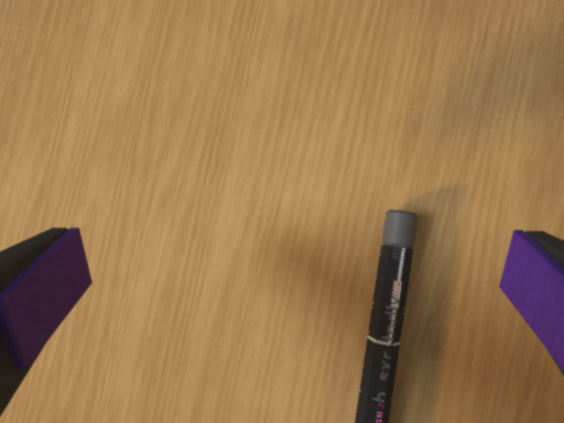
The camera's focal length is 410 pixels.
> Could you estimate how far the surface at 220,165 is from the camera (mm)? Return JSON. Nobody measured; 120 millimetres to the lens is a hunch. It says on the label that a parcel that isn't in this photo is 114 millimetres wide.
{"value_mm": 160}
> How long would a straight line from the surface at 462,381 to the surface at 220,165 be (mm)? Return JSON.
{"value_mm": 114}
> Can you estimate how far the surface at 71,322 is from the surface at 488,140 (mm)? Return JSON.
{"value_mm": 174}
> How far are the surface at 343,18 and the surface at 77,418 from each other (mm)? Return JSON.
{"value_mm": 187}
